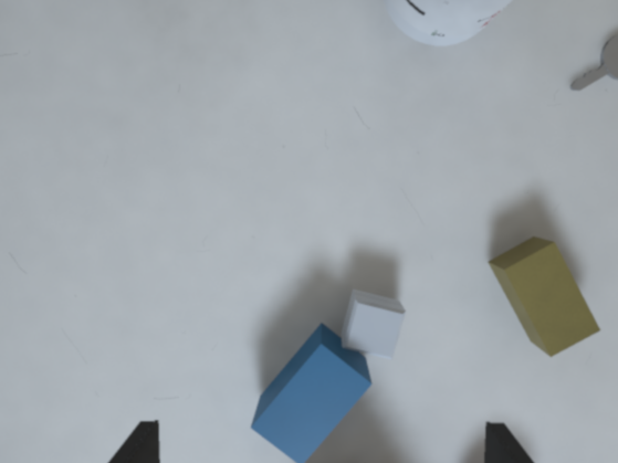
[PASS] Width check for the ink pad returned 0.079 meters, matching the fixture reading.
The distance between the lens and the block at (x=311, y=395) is 0.228 meters.
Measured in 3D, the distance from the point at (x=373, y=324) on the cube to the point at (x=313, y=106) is 0.109 meters.
